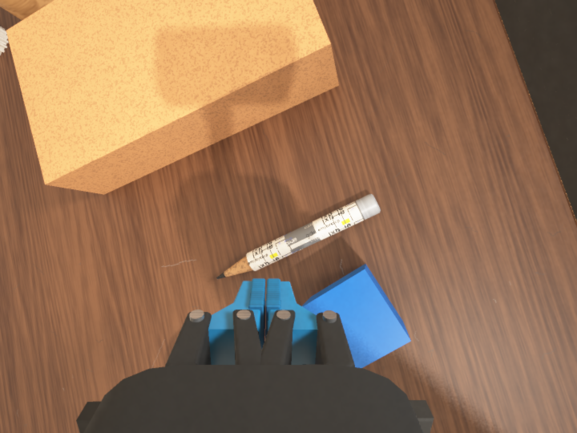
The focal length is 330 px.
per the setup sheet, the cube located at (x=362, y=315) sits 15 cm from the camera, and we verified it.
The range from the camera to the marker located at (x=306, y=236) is 18 cm.
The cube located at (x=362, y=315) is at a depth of 15 cm.
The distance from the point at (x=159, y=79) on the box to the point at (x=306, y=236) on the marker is 11 cm.
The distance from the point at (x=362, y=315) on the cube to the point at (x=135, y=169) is 16 cm.
